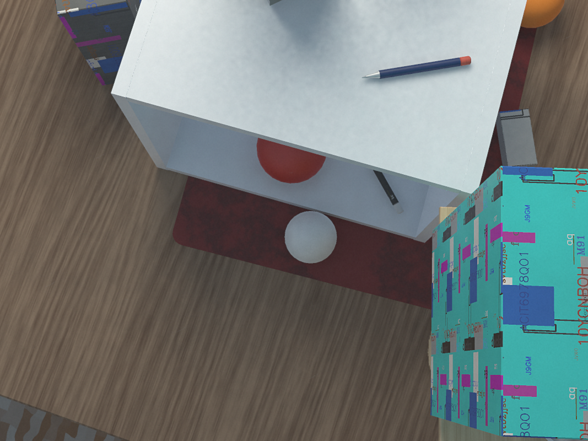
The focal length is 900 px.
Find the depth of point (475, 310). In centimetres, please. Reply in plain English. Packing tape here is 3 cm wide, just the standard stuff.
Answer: In camera coordinates, point (475, 310) has a depth of 57.2 cm.
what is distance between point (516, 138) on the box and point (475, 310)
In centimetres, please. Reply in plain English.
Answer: Straight-line distance, point (516, 138) on the box to point (475, 310): 50.1 cm.
